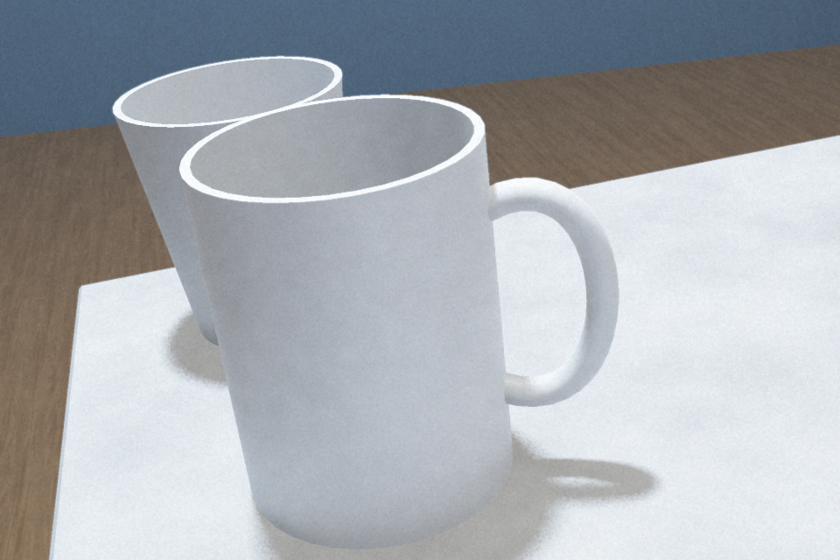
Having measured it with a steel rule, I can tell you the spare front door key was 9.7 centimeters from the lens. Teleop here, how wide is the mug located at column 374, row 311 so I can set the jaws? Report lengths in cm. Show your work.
Depth ≈ 32.1 cm
Edge pixels: (220, 353), (615, 265)
Span in the image = √((615 - 220)² + (353 - 265)²) = 405 px
Focal length ≈ 1070 px
Actual span = depth × span in the image / focal length = 32.1 × 405 / 1070 = 12.2 cm
